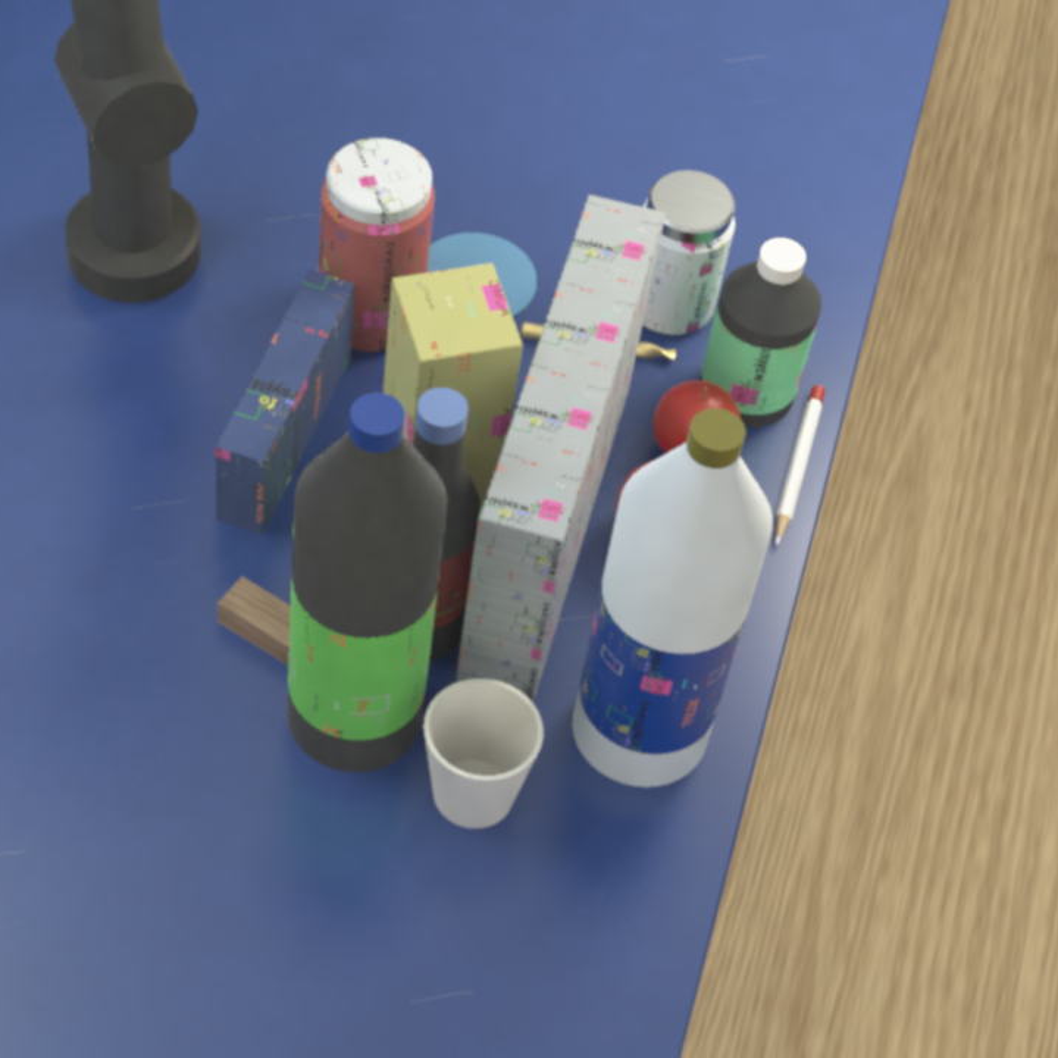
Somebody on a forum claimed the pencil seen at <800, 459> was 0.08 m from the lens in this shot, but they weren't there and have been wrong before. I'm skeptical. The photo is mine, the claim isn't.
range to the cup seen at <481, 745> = 1.53 m
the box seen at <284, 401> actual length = 0.19 m
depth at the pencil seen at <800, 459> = 1.68 m
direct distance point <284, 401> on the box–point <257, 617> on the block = 0.15 m
